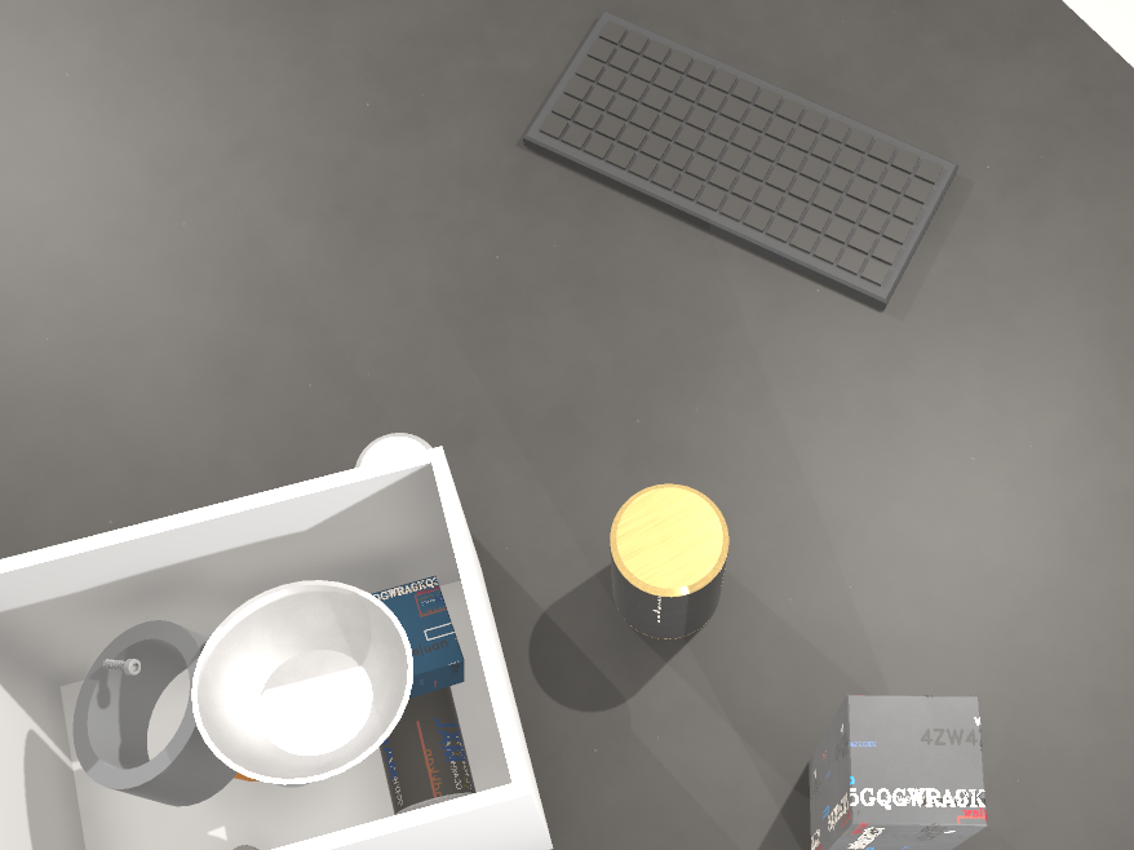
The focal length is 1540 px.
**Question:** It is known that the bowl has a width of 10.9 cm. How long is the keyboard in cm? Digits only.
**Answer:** 26.5

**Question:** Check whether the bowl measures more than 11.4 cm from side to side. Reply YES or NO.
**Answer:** NO

